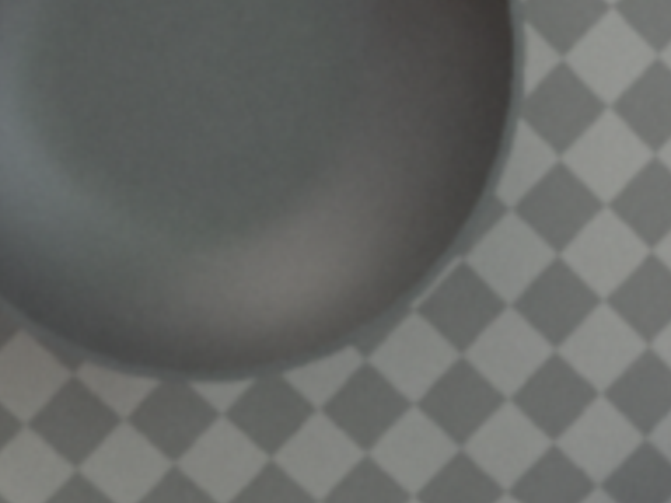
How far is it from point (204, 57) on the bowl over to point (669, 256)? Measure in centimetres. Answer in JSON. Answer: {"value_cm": 14.5}
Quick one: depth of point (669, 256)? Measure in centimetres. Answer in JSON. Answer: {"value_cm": 40.8}
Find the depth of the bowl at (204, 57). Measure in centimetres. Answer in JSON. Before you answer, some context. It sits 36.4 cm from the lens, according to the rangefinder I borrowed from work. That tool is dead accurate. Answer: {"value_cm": 36.4}
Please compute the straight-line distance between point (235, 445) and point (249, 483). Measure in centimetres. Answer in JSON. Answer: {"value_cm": 1.2}
